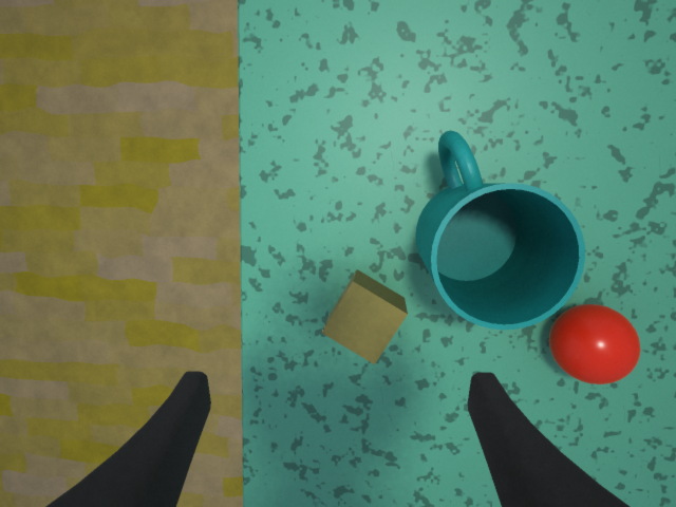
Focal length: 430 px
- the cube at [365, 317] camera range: 31 cm
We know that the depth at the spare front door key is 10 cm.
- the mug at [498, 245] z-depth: 33.2 cm
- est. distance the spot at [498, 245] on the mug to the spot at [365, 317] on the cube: 11.8 cm
